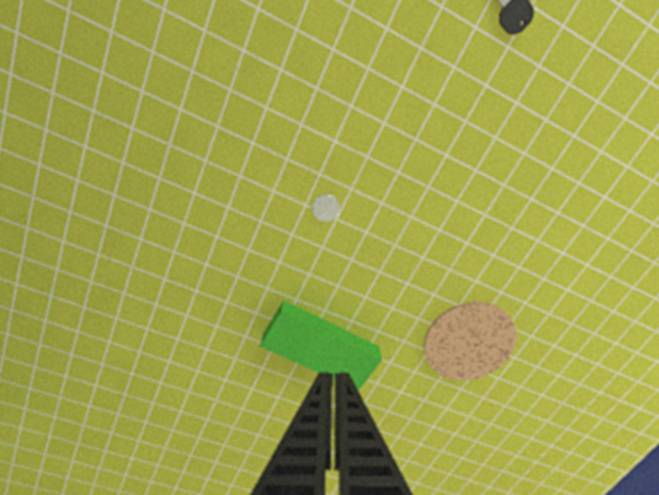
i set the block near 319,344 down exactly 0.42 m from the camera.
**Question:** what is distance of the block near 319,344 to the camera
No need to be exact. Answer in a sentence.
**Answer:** In camera coordinates, the block near 319,344 has a depth of 0.42 m.

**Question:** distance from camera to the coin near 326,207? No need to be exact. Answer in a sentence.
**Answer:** The range from the camera to the coin near 326,207 is 0.39 m.

